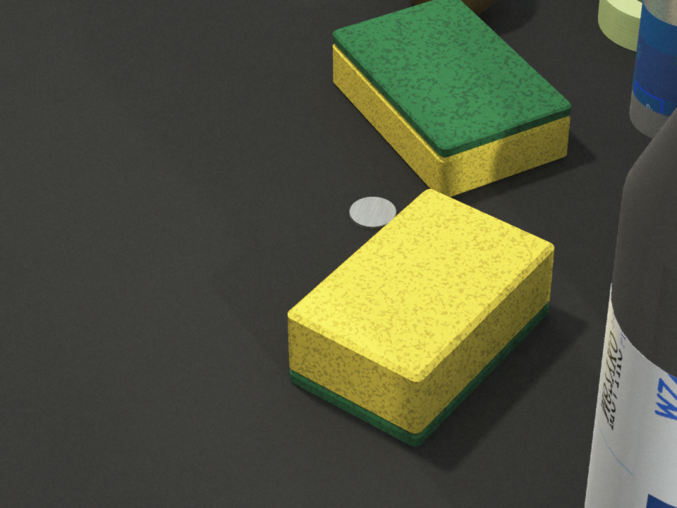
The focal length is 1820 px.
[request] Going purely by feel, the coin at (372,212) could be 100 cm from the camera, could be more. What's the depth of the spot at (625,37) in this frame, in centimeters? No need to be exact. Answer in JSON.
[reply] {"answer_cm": 88}
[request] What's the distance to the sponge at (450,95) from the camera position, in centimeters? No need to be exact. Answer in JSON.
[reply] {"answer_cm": 80}
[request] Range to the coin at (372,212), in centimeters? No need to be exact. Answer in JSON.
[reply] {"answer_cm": 78}
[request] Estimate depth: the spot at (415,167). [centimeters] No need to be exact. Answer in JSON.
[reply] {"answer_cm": 80}
